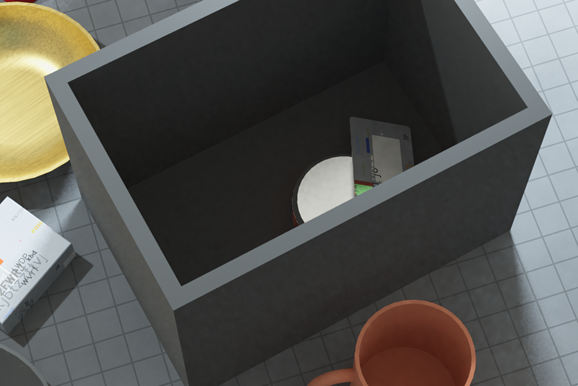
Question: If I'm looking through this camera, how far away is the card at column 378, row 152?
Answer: 1272 mm from the camera.

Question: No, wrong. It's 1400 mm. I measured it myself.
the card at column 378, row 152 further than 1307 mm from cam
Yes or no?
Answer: Yes.

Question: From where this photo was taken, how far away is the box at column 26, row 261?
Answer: 1363 mm from the camera.

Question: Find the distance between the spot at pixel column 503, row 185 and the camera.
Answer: It's 1281 mm away.

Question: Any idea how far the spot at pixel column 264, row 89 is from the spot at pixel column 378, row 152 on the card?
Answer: I get 118 mm.

